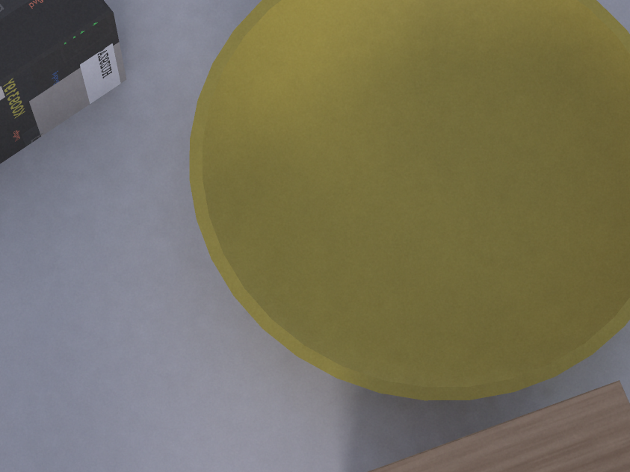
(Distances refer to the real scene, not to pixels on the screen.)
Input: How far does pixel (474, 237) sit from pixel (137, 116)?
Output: Roughly 8.9 centimetres
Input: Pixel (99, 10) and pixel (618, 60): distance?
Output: Roughly 12.3 centimetres
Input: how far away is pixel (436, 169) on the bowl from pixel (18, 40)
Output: Roughly 10.5 centimetres
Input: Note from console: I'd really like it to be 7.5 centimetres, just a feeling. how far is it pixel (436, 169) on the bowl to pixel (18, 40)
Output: Roughly 10.5 centimetres
